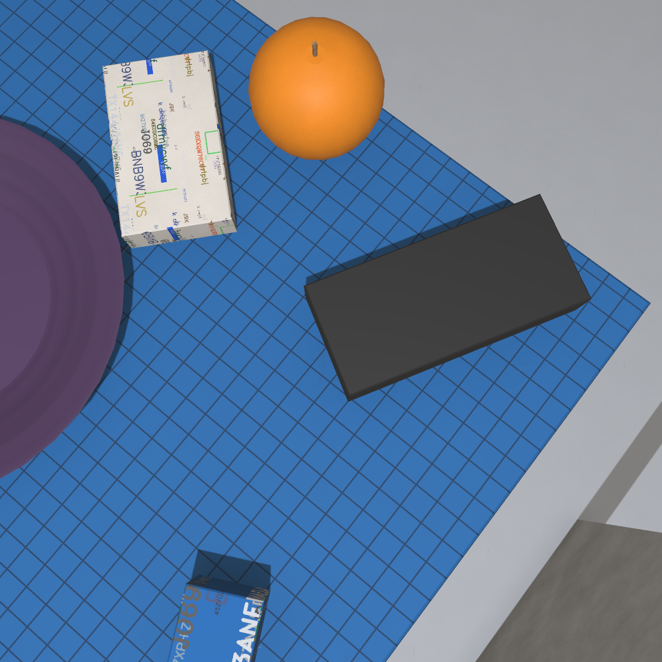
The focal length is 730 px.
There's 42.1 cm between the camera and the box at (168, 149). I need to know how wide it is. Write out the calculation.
Depth = 42.1 cm (as stated)
Edges: (112, 157), (223, 141)
Span in the image = √((223 − 112)² + (157 − 141)²) = 112 px
Real span = depth × span in the image / focal length = 42.1 × 112 / 730 = 6.5 cm
